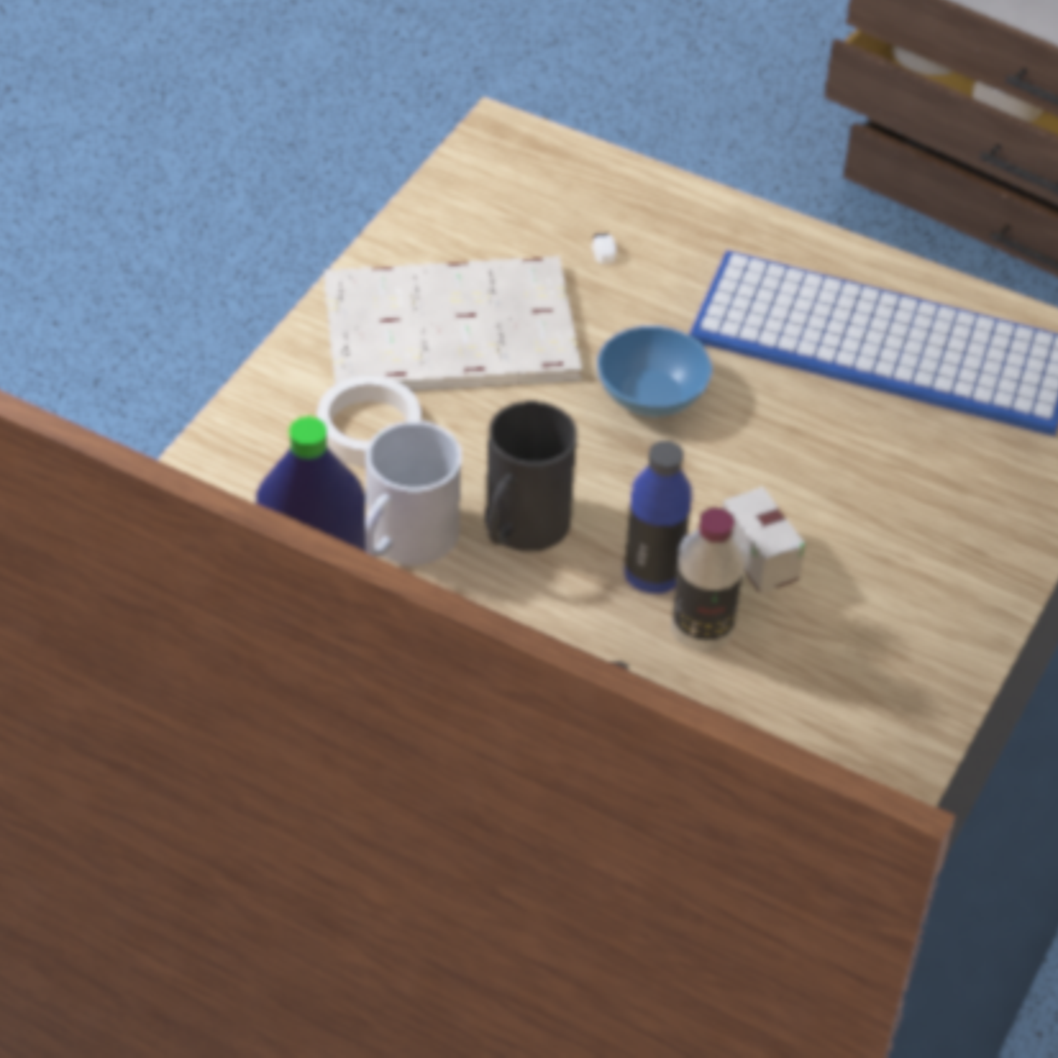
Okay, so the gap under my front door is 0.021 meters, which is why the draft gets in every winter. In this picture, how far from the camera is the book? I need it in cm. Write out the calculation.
Real size ≈ 23.0 cm
Edge pixels: (331, 333), (569, 318)
Size in pixels = √((569 − 331)² + (333 − 318)²) = 238 px
Focal length ≈ 2570 px
Distance from the camera = focal length × real size ÷ size in pixels = 2570 × 23.0 ÷ 238 = 248.4 cm
